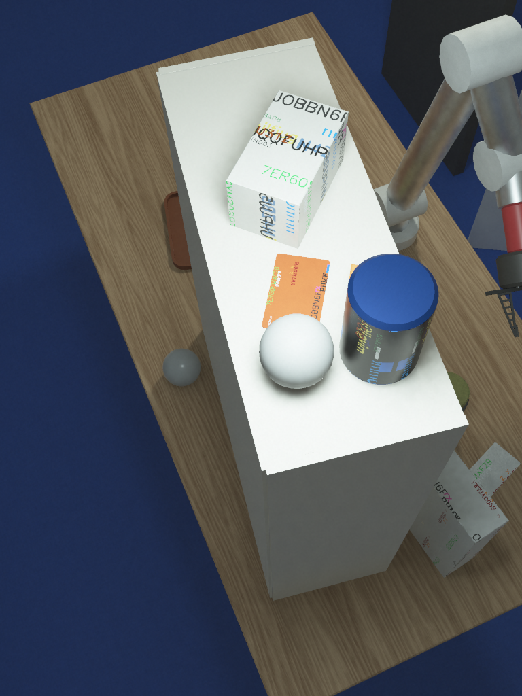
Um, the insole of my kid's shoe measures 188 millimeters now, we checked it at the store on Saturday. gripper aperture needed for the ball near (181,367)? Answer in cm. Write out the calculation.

Depth ≈ 136.8 cm
Edge pixels: (162, 367), (200, 367)
Size in pixels = 200 − 162 = 38 px
Focal length ≈ 790 px
Actual size = depth × size in pixels ÷ focal length = 136.8 × 38 ÷ 790 = 6.6 cm
